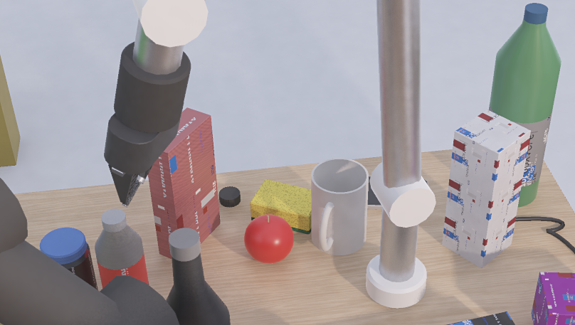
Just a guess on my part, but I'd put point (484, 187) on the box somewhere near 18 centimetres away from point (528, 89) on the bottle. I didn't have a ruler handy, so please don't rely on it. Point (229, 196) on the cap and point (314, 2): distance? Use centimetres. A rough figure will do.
About 190 centimetres.
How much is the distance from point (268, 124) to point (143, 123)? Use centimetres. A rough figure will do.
About 172 centimetres.
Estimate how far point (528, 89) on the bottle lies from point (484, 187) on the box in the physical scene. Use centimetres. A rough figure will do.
About 16 centimetres.
